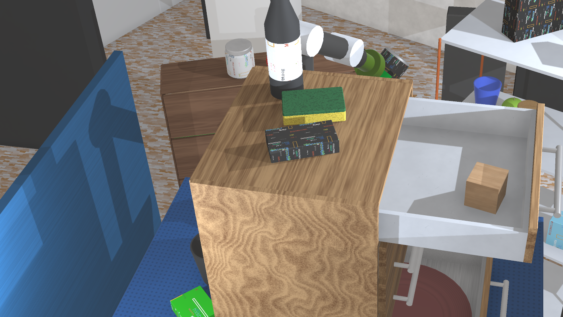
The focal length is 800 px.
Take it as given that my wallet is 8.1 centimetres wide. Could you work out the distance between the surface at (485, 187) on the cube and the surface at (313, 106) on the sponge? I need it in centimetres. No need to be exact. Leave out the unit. 31
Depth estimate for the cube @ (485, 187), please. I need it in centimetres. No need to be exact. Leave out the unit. 126
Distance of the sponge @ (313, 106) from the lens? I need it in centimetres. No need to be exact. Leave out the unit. 136
